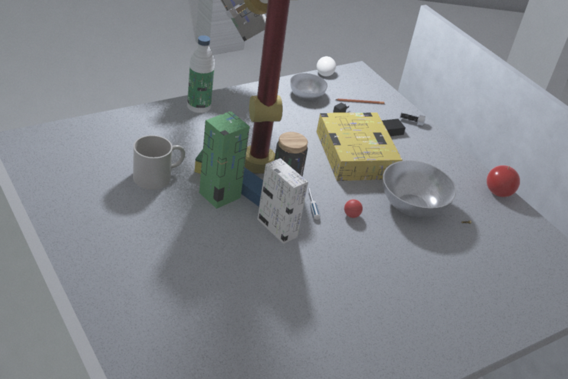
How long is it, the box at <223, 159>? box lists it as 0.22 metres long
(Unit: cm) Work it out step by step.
Actual size = 22.0 cm (your figure)
No estimate is needed, so the answer is 22.0 cm.
